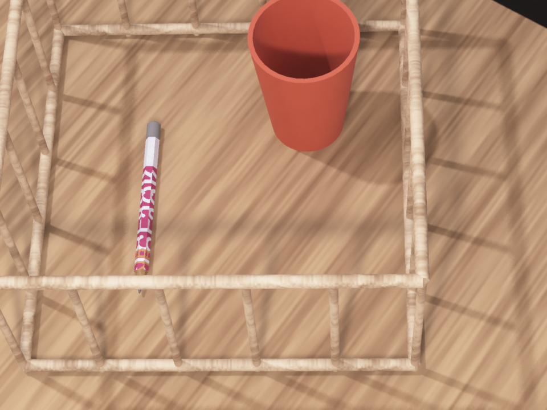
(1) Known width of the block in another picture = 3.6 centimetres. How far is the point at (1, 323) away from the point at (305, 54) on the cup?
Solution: Around 26.1 centimetres, point to point.
